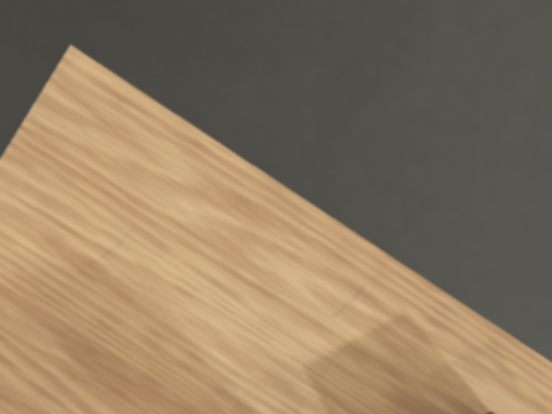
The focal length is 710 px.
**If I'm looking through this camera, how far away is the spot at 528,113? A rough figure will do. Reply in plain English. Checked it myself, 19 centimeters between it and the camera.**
It's 19 centimeters away.

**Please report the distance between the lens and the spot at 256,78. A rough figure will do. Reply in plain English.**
The camera is 18 centimeters from the spot at 256,78.

